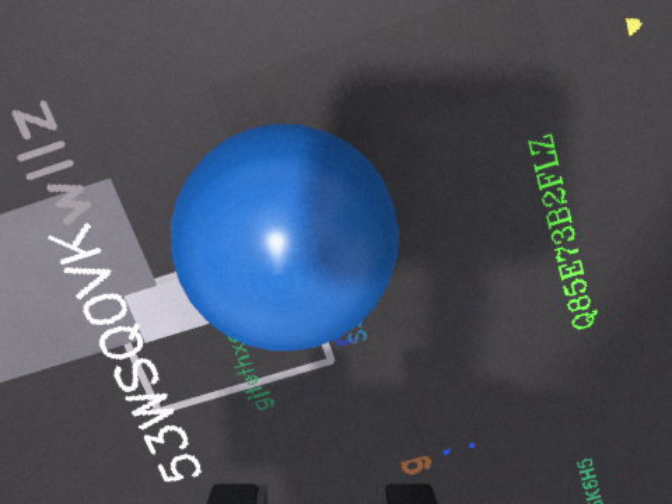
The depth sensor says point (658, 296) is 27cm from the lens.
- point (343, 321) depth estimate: 21cm.
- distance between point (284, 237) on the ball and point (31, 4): 12cm.
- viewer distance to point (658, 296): 27cm.
